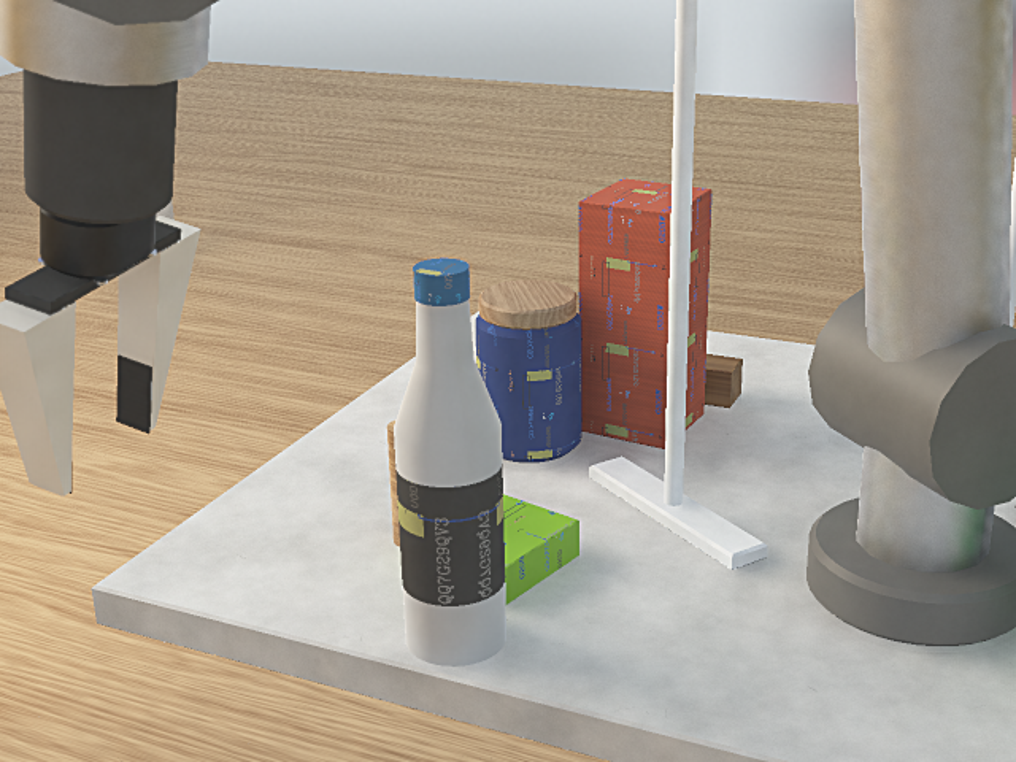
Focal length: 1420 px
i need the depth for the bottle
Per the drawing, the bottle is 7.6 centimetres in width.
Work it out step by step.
Actual span = 7.6 cm, as given
Edges: (395, 464), (500, 460)
Span in the image = √((500 - 395)² + (464 - 460)²) = 105 px
Depth = focal length × actual span / span in the image = 1420 × 7.6 / 105 = 102.8 cm
